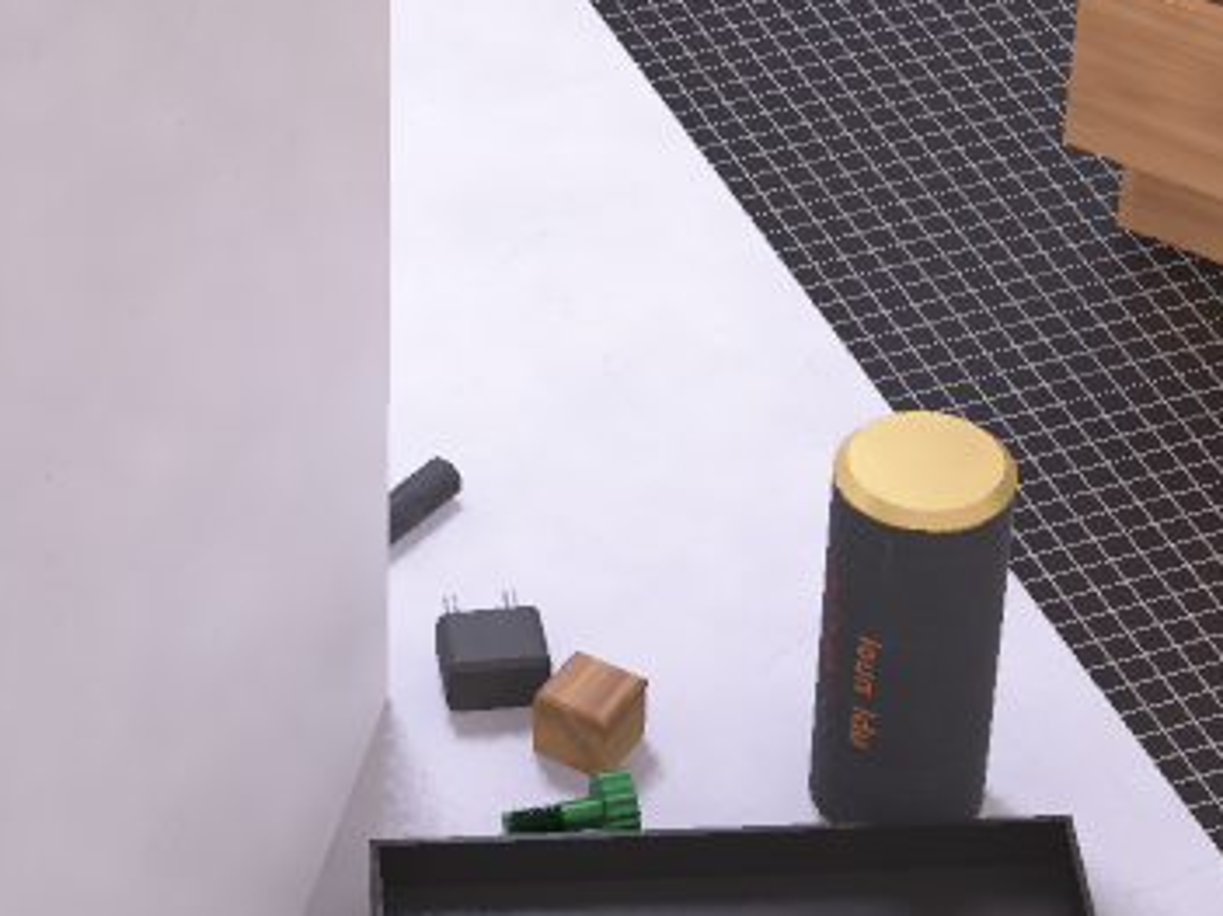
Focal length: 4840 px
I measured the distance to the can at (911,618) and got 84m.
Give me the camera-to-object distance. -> Roughly 1.39m. The 84m figure must have the wrong number or unit.
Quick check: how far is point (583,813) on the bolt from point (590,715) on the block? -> 0.03m
